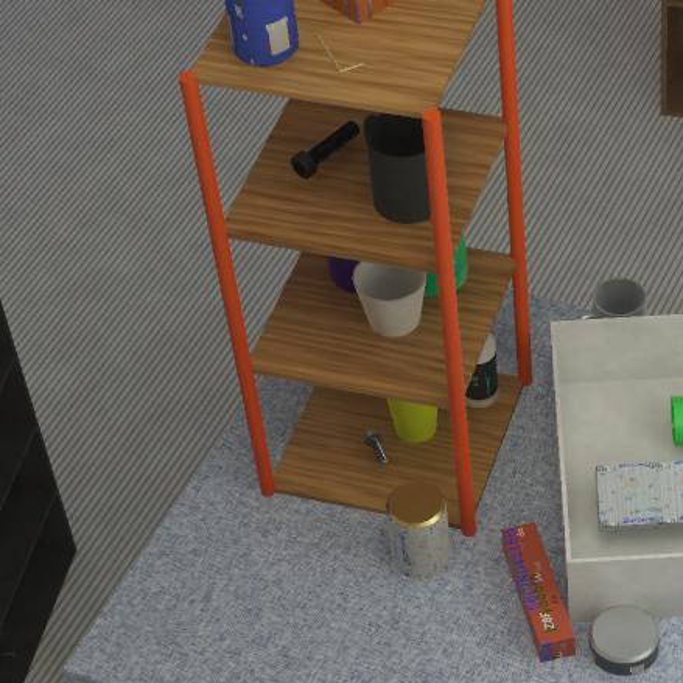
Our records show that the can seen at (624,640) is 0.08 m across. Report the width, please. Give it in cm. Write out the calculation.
Physical span ≈ 8.0 cm, as given
Answer: 8.0 cm
